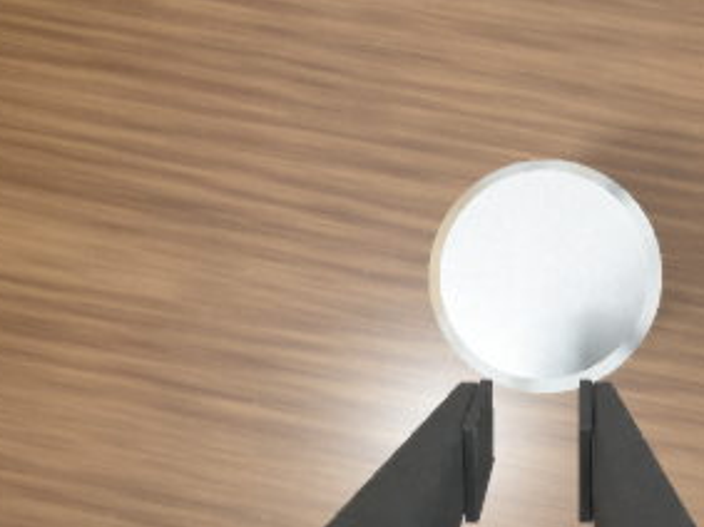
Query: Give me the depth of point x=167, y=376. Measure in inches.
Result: 14.6
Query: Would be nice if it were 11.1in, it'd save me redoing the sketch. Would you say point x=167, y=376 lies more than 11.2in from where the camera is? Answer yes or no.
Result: Yes.
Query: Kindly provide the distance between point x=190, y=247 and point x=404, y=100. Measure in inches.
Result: 4.5
